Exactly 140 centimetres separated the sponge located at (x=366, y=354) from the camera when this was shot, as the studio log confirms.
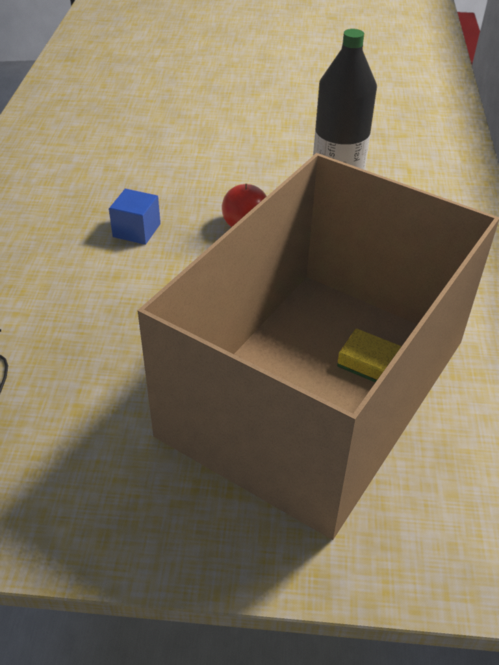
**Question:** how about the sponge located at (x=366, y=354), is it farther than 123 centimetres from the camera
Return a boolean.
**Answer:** true

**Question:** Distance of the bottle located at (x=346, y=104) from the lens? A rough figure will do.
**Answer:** around 154 centimetres

